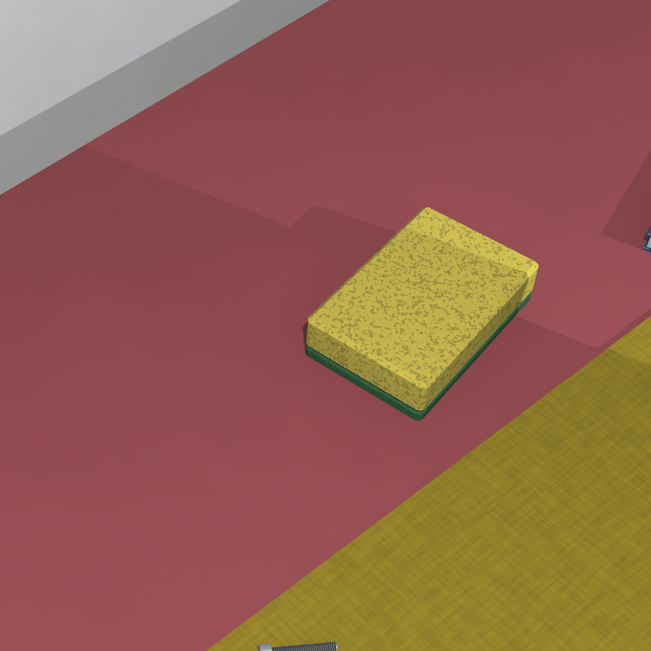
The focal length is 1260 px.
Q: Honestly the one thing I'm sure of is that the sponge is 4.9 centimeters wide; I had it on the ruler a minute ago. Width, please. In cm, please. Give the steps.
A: Actual size = 4.9 cm (from the question)
There's nothing to calculate: the width is 4.9 cm.
